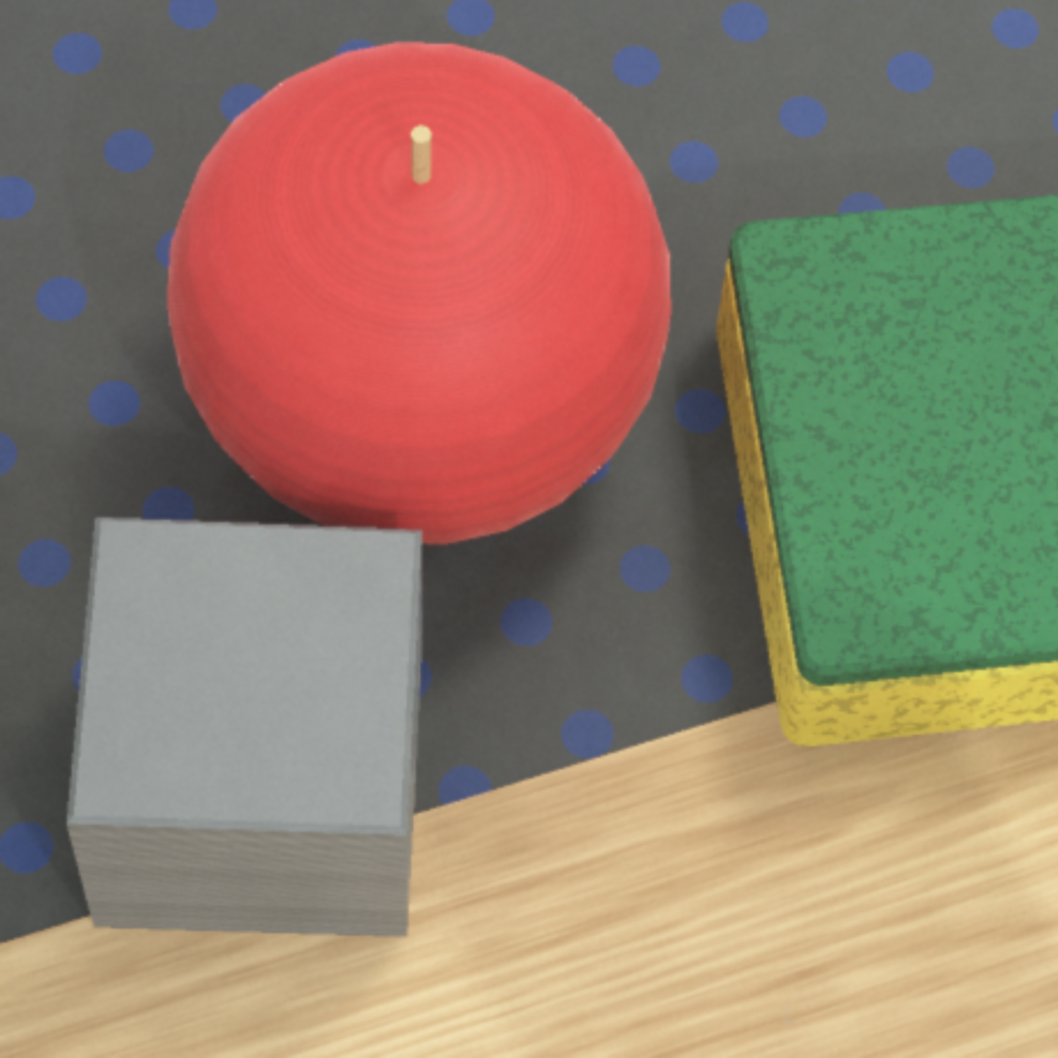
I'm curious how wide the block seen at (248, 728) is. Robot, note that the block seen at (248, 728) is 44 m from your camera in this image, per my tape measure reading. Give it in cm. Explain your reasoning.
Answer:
44 m can't be right, so I'll go by the picture.
Depth ≈ 43.9 cm
Edges: (78, 721), (417, 735)
Span in pixels = √((417 − 78)² + (735 − 721)²) = 339 px
Focal length ≈ 3450 px
True span = depth × span in pixels ÷ focal length = 43.9 × 339 ÷ 3450 = 4.3 cm
